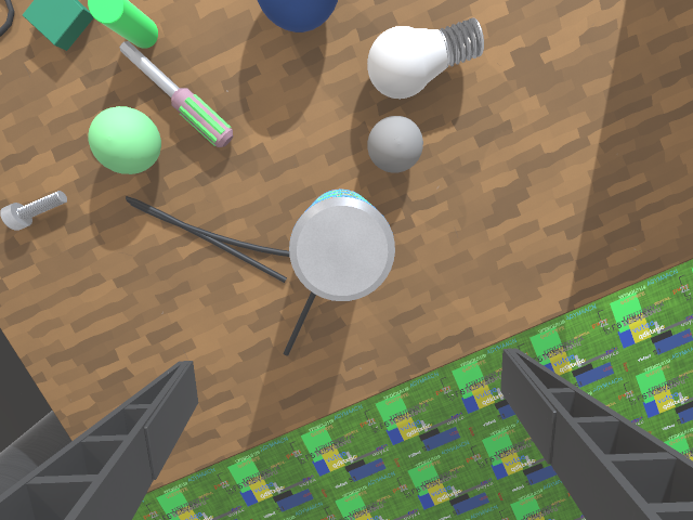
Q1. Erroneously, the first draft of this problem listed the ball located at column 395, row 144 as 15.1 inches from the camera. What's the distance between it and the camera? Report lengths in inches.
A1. 11.9

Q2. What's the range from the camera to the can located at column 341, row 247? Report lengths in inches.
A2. 8.6

